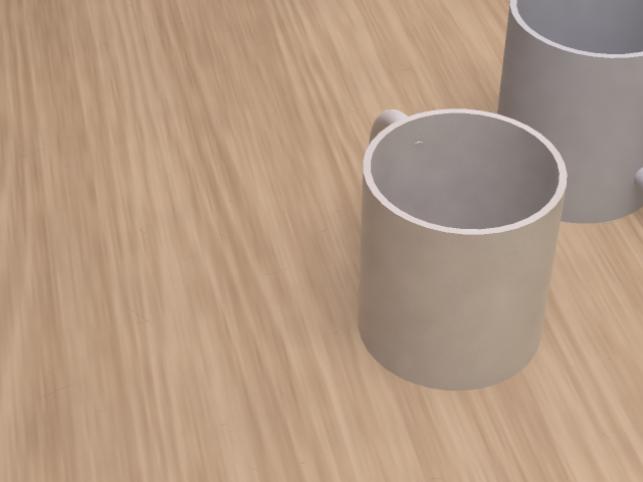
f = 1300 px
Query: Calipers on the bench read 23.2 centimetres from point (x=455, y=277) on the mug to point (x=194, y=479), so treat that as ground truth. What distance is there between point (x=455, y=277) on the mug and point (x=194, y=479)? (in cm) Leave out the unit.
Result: 23.2
